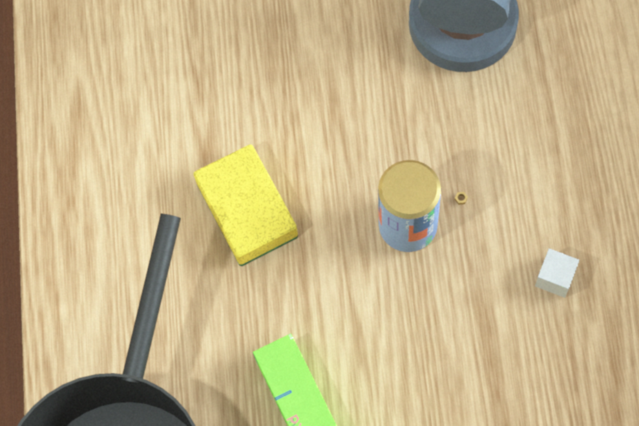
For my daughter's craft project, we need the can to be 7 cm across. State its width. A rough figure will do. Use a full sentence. The can has a width of 6 cm.
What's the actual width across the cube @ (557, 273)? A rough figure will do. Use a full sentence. Measured across, the cube @ (557, 273) comes to 3 cm.
